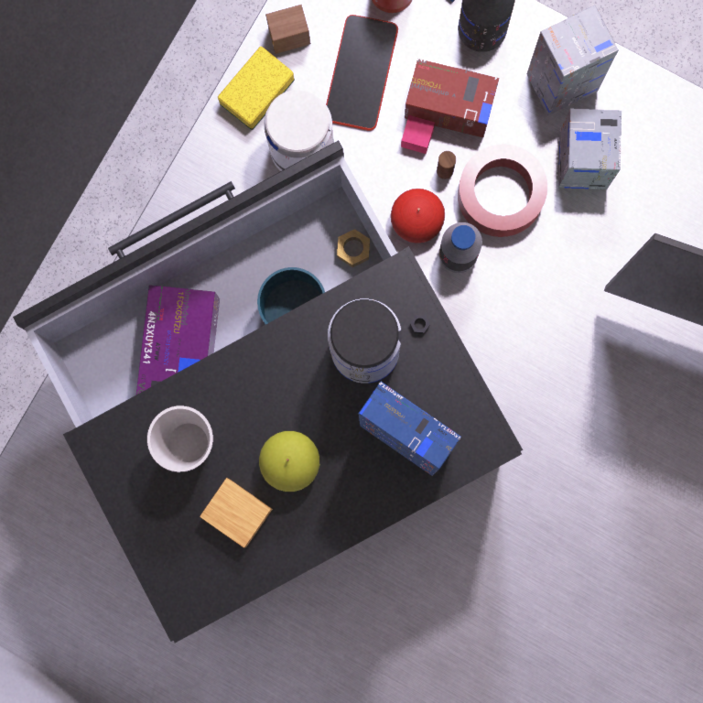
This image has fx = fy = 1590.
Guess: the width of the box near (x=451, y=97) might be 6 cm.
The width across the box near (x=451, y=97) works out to 11 cm.
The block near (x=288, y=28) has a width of 5 cm.
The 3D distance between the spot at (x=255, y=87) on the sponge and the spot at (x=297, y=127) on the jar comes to 15 cm.
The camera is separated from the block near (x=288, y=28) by 210 cm.
